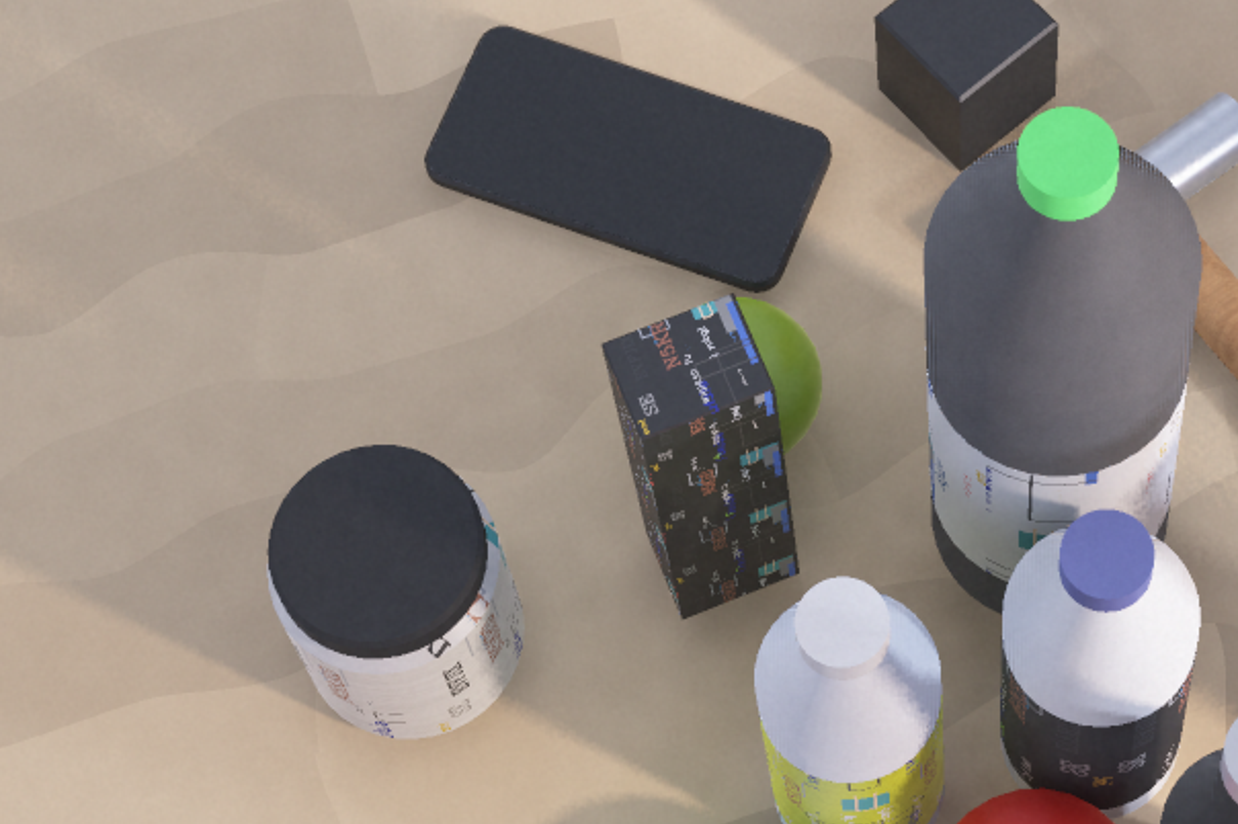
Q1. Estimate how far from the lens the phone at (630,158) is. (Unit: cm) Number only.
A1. 145

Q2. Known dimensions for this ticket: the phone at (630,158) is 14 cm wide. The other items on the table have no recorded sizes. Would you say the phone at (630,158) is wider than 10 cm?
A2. Yes

